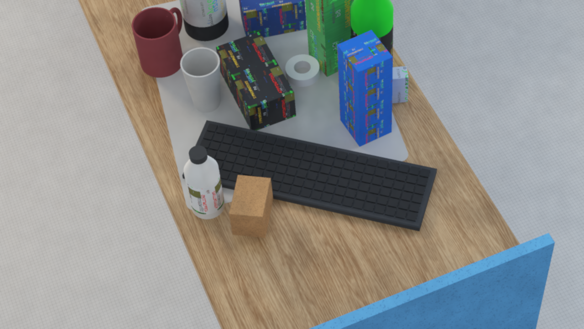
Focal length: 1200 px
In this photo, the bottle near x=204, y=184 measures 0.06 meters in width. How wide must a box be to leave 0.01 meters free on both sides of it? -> 0.08 meters.
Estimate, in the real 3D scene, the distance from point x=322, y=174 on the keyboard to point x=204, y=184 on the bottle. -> 0.24 meters.
